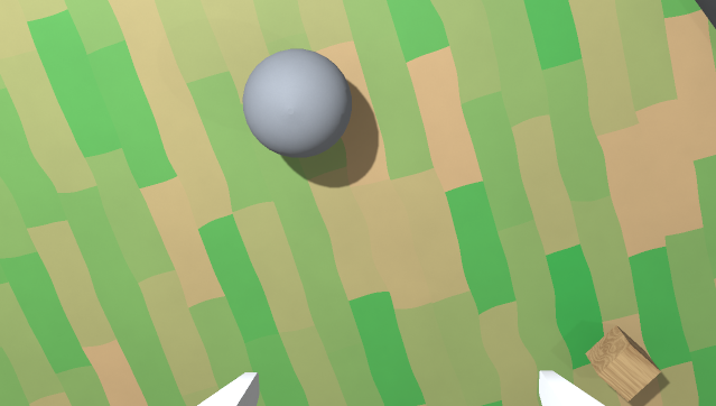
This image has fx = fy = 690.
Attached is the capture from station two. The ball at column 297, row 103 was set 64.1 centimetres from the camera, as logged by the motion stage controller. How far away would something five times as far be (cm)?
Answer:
320.5 cm
